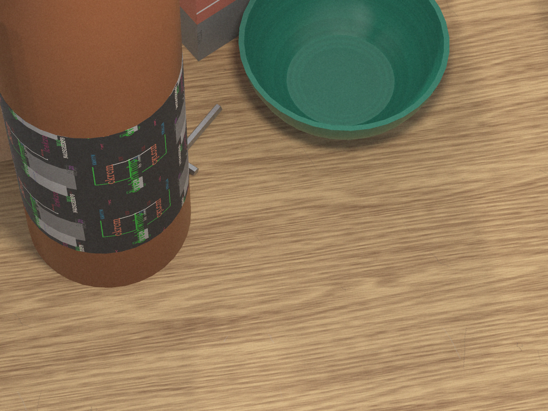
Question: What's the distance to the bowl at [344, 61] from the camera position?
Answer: 1012 mm

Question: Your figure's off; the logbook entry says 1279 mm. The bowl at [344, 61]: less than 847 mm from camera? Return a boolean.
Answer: false

